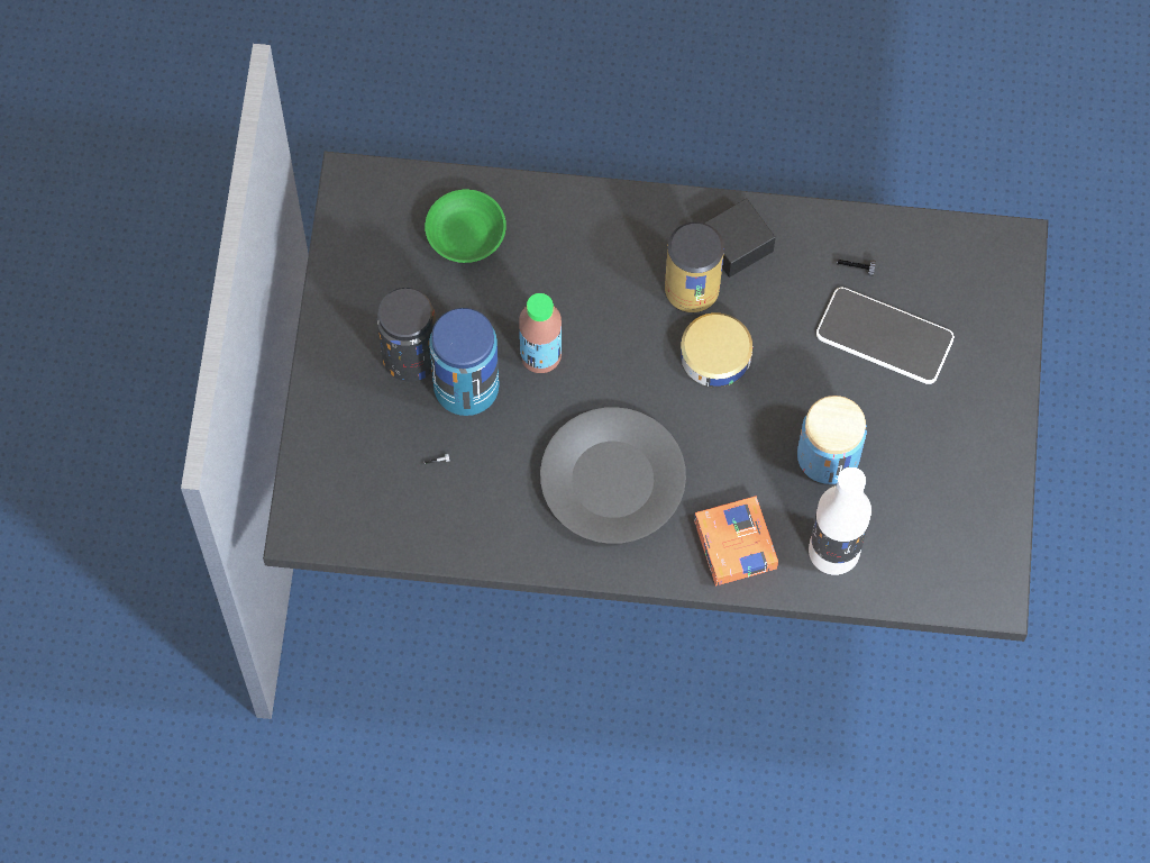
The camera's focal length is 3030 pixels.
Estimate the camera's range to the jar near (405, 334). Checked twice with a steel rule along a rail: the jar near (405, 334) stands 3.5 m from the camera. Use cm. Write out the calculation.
Distance from the camera = 350.0 cm, as given
Answer: 350.0 cm
